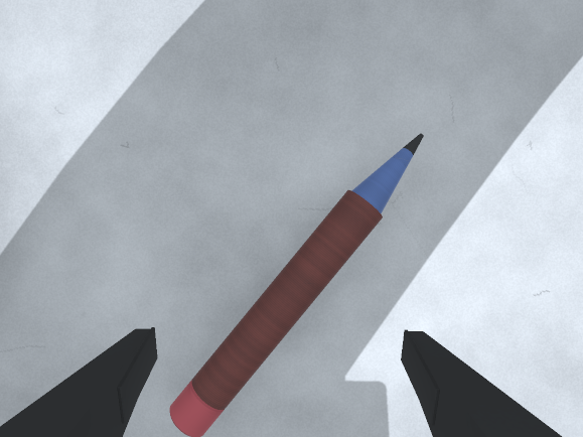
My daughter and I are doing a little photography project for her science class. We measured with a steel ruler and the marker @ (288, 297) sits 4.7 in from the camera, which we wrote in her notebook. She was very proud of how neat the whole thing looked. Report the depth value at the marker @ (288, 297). 4.7 in
